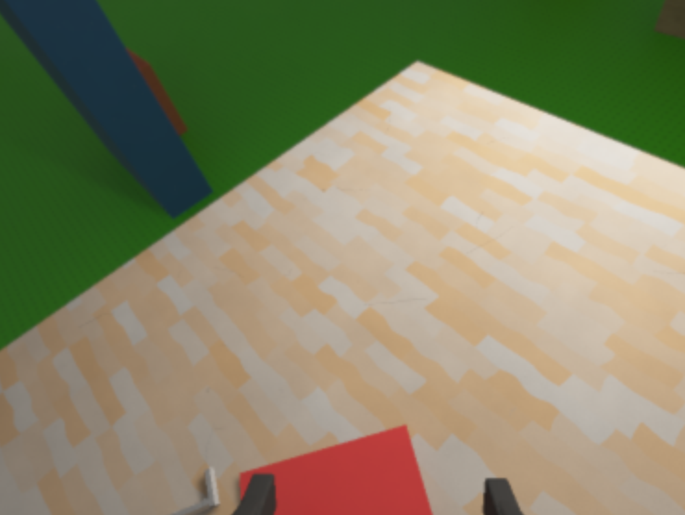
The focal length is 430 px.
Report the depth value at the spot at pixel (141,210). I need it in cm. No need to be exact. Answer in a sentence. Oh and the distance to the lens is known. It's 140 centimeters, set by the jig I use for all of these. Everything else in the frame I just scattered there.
The distance from the camera to the spot at pixel (141,210) is 140 centimeters.

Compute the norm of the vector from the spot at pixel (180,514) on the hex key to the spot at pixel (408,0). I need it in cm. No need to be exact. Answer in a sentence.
The 3D distance between the spot at pixel (180,514) on the hex key and the spot at pixel (408,0) comes to 210 centimeters.

